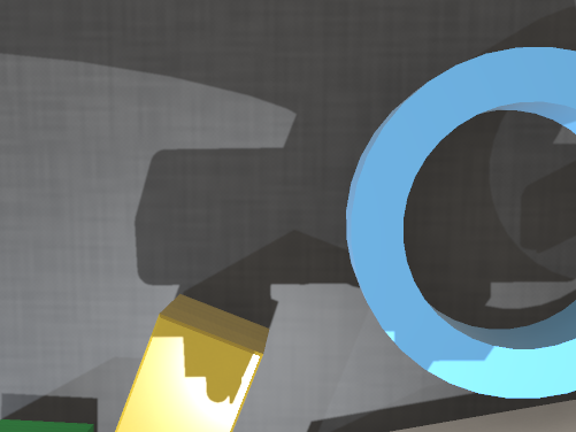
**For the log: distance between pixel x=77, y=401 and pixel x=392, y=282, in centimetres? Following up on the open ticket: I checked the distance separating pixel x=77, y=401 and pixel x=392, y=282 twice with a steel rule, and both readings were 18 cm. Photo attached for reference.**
18

